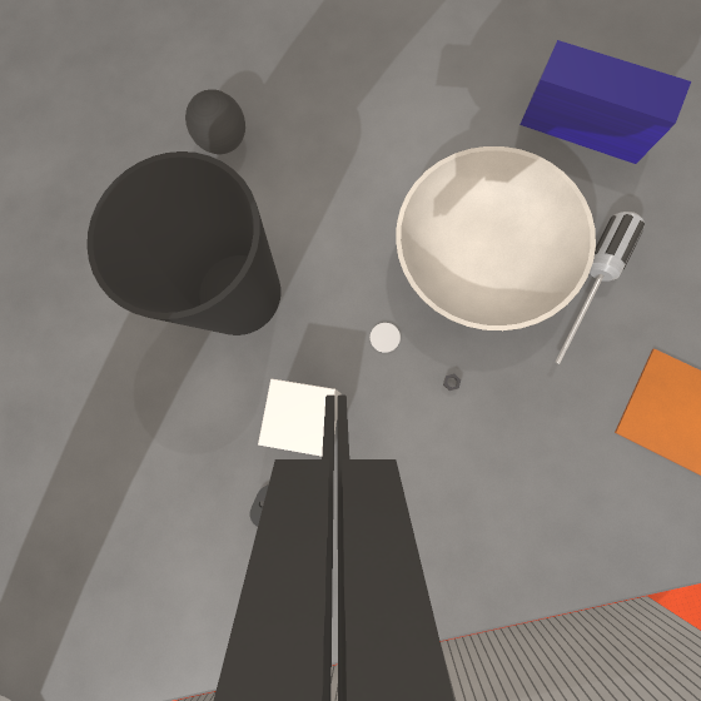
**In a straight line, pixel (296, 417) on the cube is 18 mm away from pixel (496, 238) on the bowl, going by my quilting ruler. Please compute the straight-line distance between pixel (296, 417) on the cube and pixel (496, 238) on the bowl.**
18 mm can't be right. It looks like about 17.6 cm.

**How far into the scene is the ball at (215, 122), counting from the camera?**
Somewhere near 28.8 cm.

